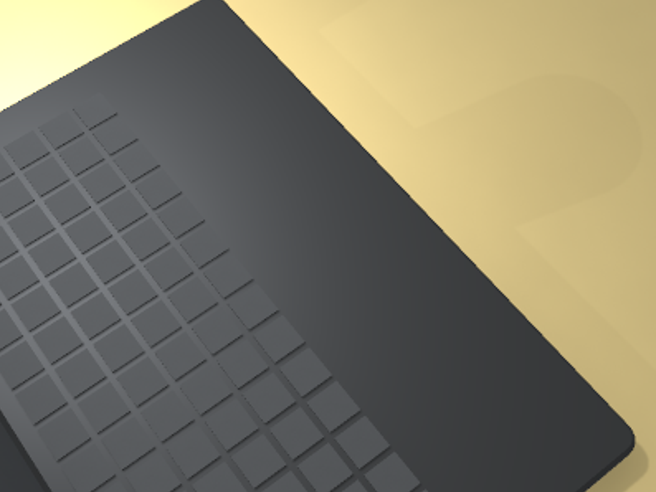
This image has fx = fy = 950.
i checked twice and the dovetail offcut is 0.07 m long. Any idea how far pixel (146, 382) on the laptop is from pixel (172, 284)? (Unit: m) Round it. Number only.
0.05
